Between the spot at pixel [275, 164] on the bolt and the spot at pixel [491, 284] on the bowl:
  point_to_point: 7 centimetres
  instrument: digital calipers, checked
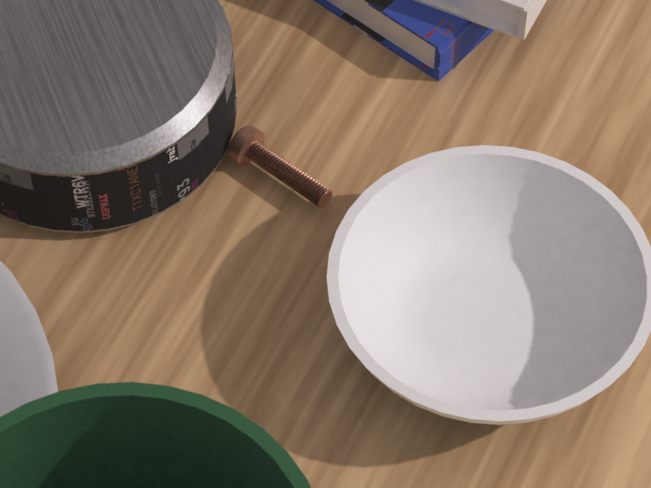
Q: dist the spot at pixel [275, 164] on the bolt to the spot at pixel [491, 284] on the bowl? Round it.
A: 7 centimetres
